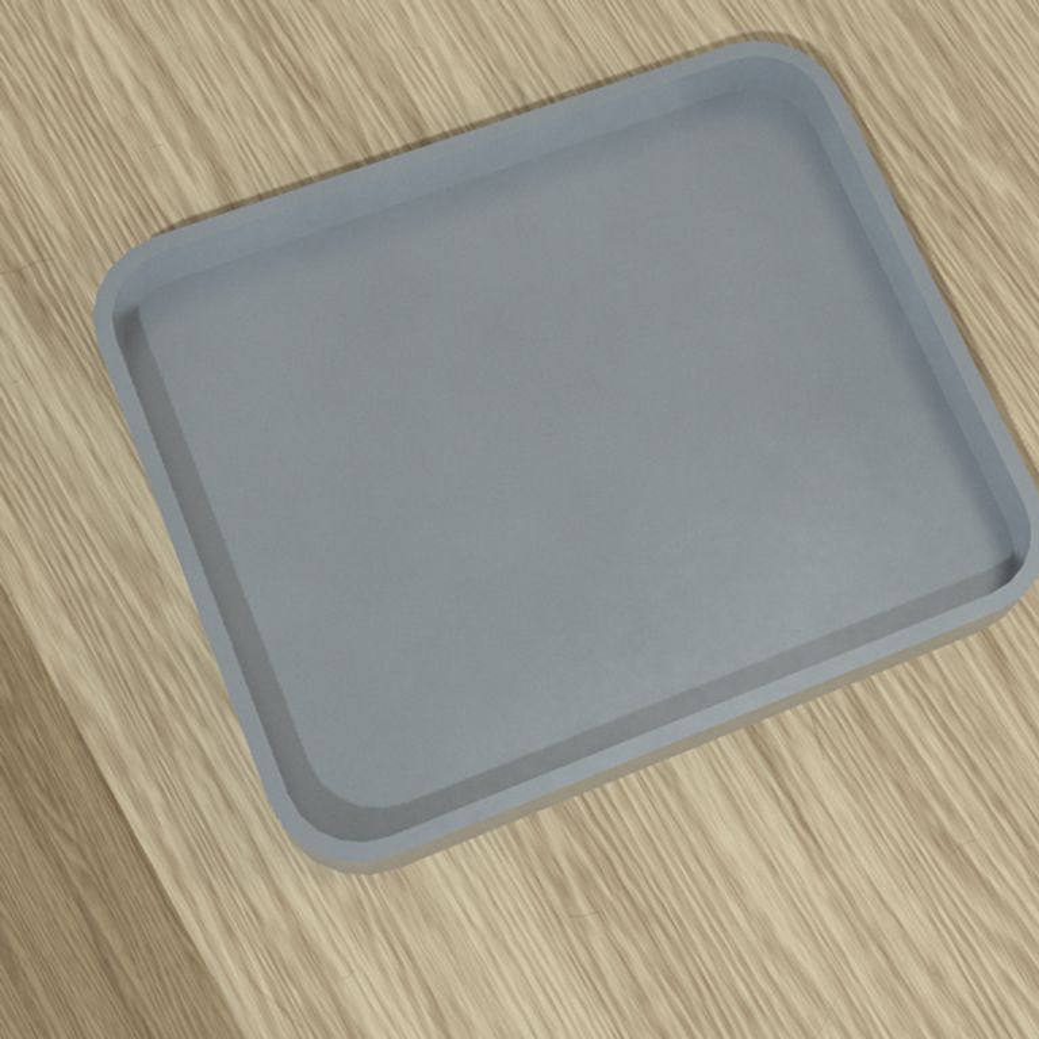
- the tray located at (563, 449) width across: 0.24 metres.
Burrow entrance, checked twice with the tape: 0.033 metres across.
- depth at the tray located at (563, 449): 0.64 metres.
